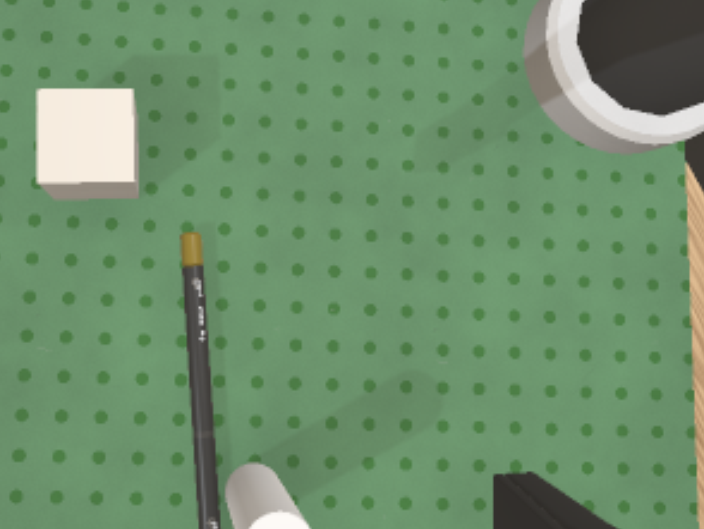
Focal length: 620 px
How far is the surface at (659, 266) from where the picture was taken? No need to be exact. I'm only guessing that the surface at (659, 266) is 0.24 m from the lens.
The distance between the lens and the surface at (659, 266) is 0.31 m.

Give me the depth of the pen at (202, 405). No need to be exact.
The camera sees the pen at (202, 405) at a depth of 0.24 m.

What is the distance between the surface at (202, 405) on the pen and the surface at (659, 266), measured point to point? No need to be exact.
Taking depth into account, the surface at (202, 405) on the pen and the surface at (659, 266) are 0.21 m apart.

